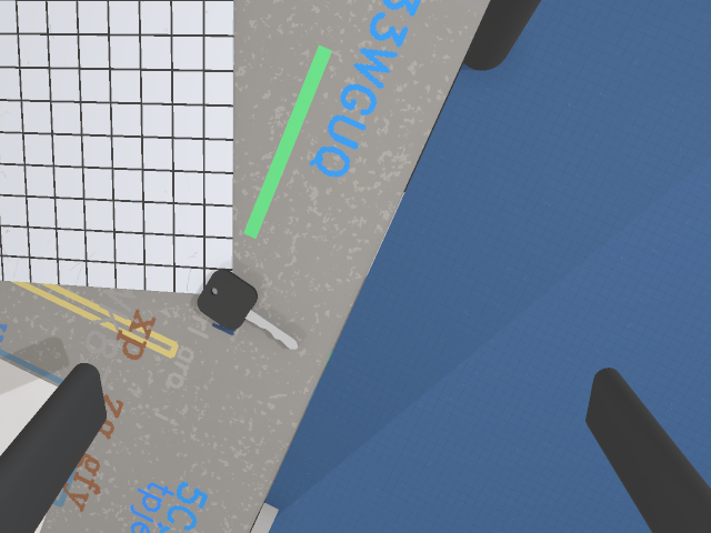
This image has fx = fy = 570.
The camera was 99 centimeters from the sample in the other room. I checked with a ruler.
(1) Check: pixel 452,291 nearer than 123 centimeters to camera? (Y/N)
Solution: Y
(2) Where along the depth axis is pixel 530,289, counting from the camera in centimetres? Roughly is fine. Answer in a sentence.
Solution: The camera is 101 centimeters from pixel 530,289.
